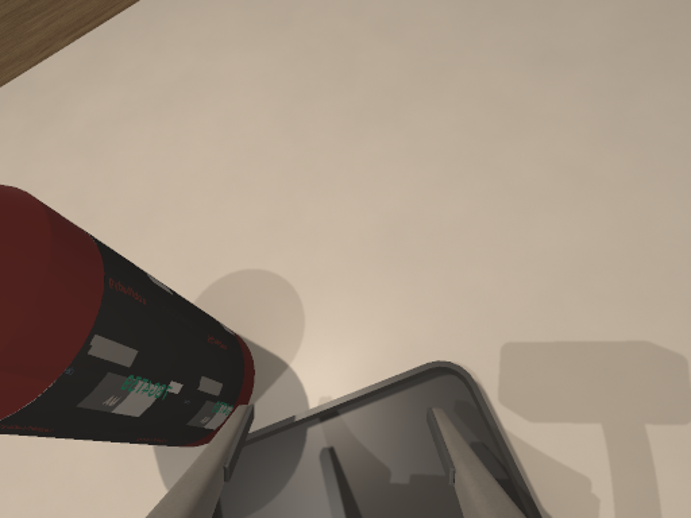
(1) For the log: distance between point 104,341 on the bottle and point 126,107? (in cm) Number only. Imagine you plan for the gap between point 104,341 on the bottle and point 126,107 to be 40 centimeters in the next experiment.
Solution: 31.2
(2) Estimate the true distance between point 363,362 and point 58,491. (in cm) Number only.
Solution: 18.3
